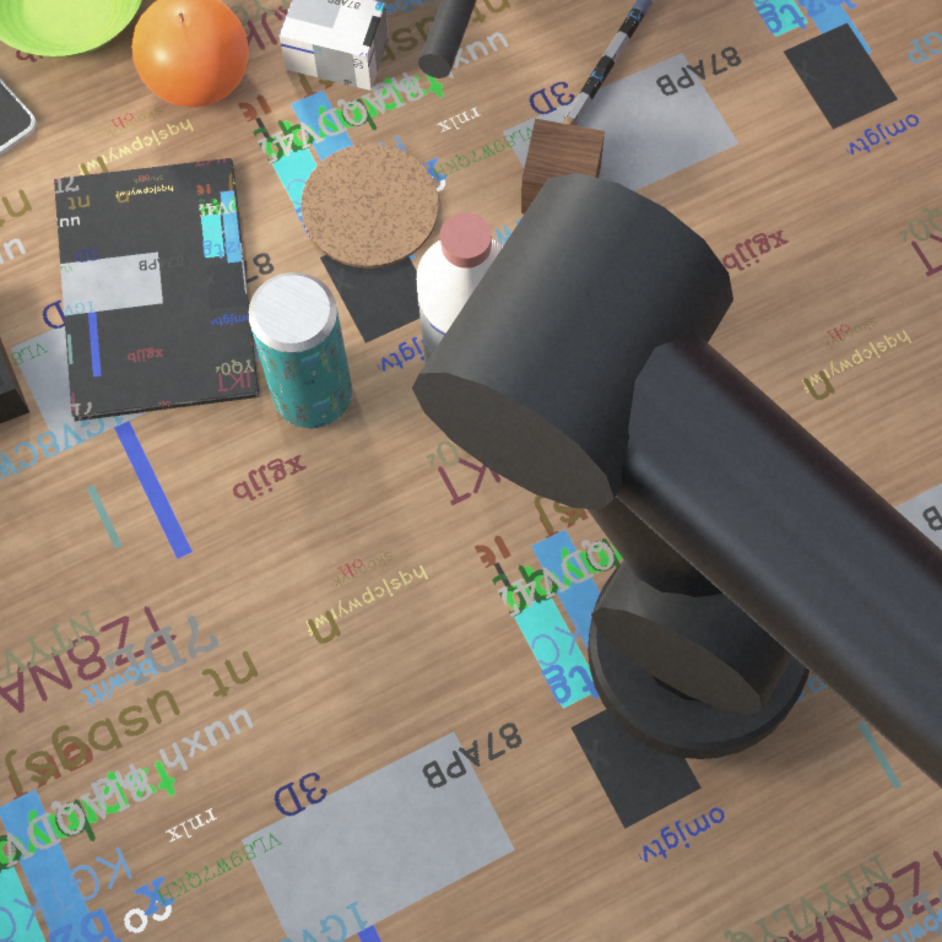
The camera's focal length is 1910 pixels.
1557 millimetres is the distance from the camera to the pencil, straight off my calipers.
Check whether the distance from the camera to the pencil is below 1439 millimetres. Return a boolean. false
